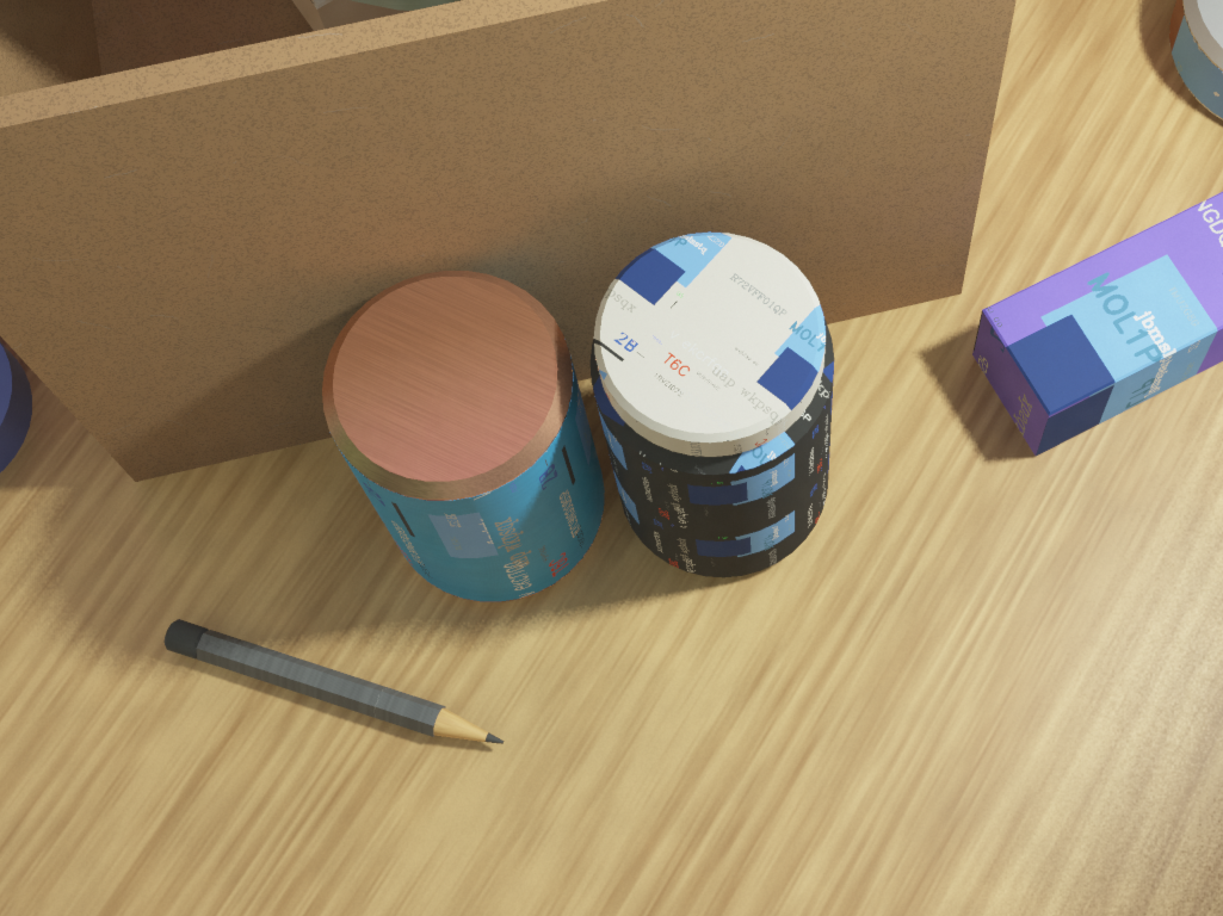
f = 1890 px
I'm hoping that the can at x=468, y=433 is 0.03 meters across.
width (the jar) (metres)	0.069
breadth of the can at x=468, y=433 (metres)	0.069
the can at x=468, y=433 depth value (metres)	0.55
